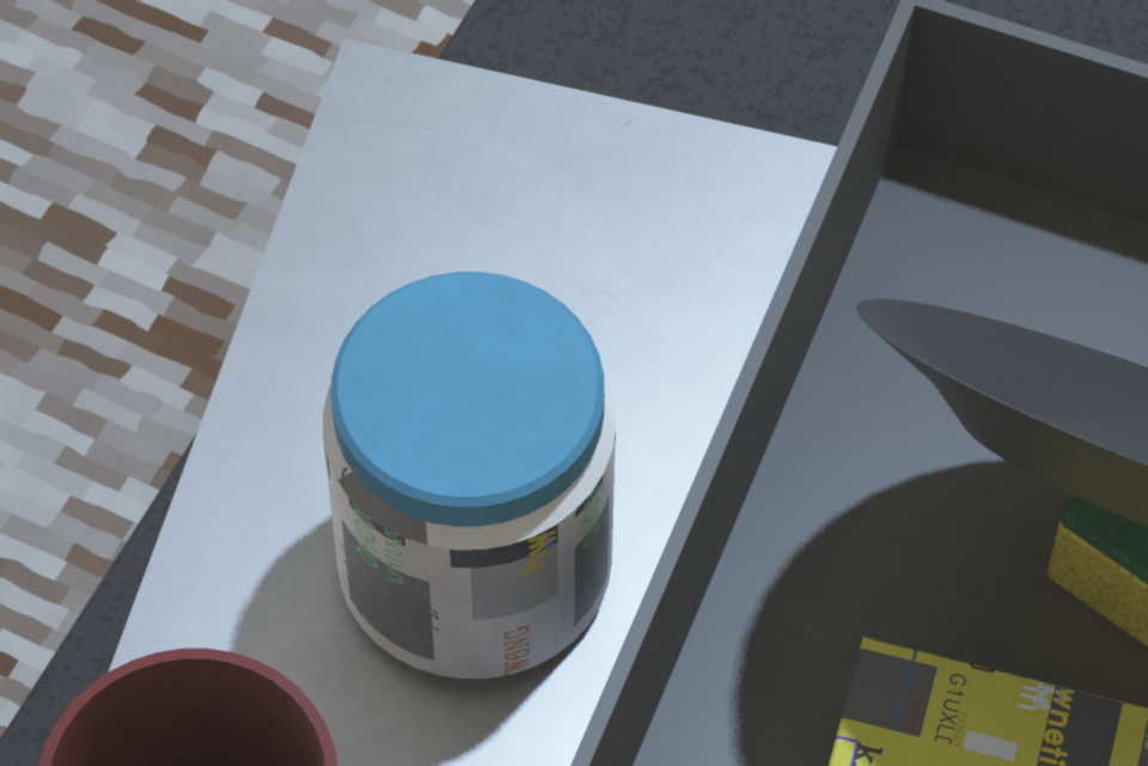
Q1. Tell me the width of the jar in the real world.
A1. 0.078 meters.

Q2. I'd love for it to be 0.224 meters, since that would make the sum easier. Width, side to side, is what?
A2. 0.078 meters.

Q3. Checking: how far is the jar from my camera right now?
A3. 0.946 meters.

